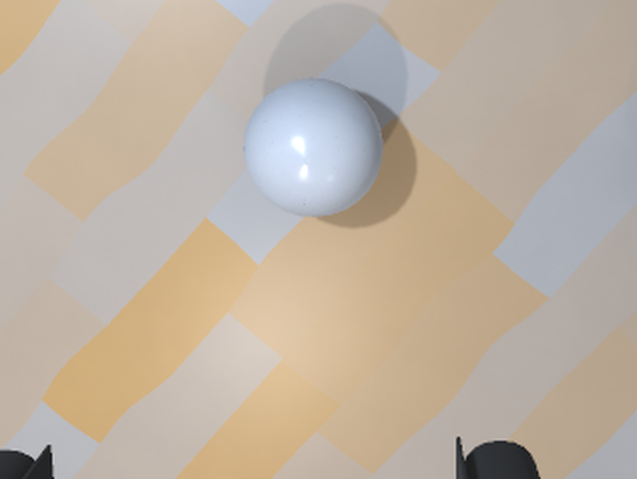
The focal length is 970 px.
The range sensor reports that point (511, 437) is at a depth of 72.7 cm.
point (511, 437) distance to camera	72.7 cm
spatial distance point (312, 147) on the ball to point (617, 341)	28.1 cm
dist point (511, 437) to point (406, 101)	26.6 cm
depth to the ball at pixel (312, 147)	59 cm
